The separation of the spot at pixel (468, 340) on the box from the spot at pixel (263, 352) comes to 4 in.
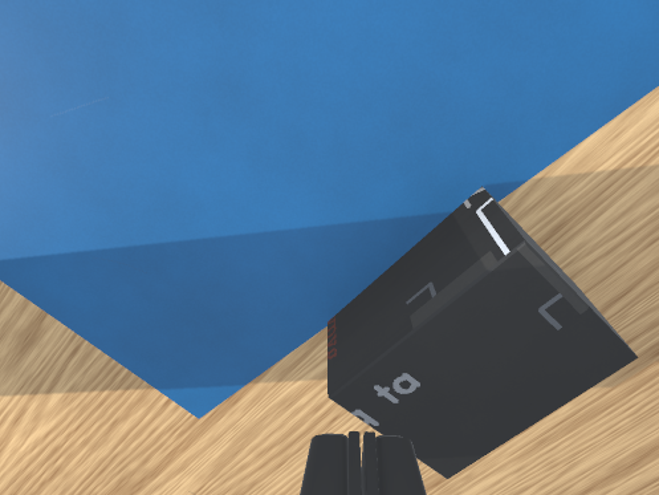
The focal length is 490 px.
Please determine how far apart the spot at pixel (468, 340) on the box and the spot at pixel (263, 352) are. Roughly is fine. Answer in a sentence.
It comes to 4 in.
